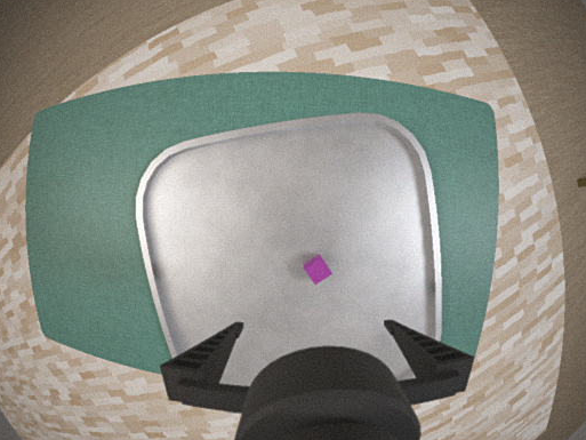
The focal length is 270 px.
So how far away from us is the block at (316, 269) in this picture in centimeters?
roughly 24 centimetres
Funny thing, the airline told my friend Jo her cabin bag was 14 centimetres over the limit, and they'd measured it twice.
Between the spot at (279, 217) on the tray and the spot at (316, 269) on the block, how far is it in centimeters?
roughly 6 centimetres
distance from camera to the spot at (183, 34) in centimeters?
roughly 25 centimetres
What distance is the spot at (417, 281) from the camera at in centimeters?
roughly 25 centimetres
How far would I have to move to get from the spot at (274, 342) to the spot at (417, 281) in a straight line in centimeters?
roughly 16 centimetres
